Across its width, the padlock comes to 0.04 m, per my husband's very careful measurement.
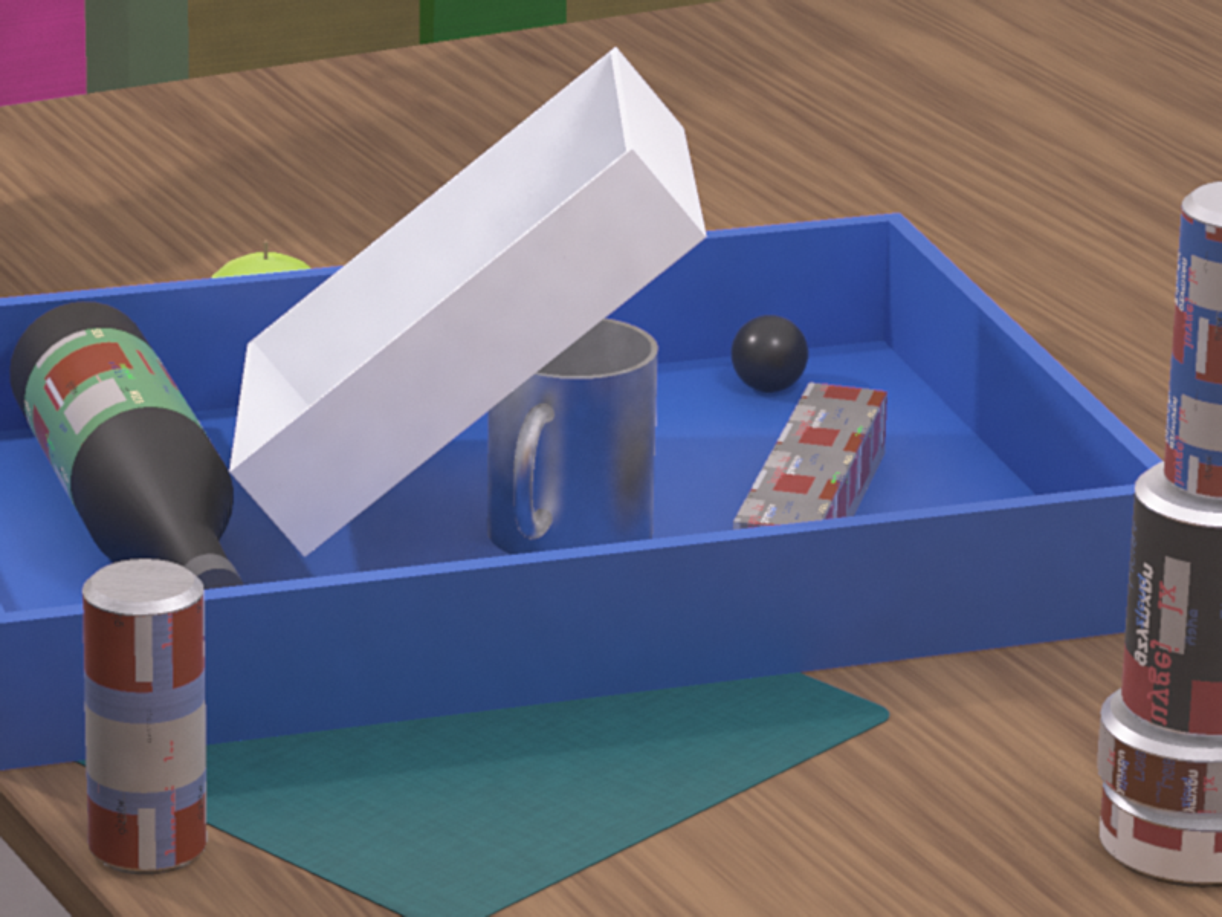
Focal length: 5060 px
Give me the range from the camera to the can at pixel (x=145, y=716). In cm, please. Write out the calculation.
Actual span ≈ 5.2 cm
Edge pixels: (85, 717), (203, 716)
Apparent span = √((203 − 85)² + (717 − 716)²) = 118 px
Distance from the camera = focal length × actual span / apparent span = 5060 × 5.2 / 118 = 223.0 cm
